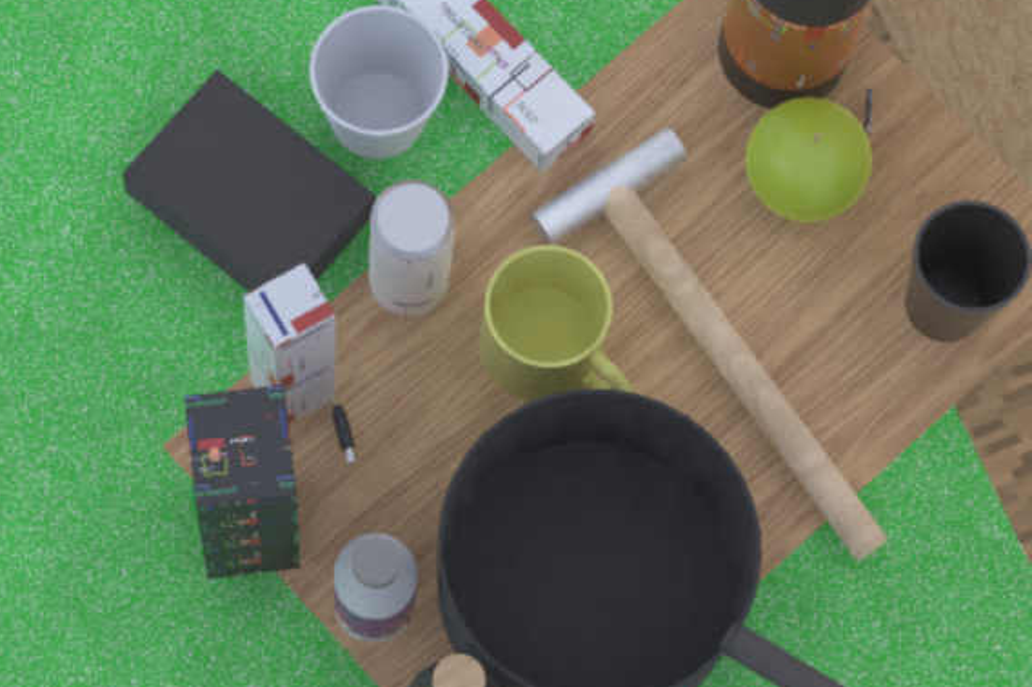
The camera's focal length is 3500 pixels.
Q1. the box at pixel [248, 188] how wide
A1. Roughly 0.1 meters

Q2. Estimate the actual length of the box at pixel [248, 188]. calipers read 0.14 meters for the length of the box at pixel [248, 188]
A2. 0.14 meters

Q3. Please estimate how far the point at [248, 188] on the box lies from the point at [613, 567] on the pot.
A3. Roughly 0.34 meters

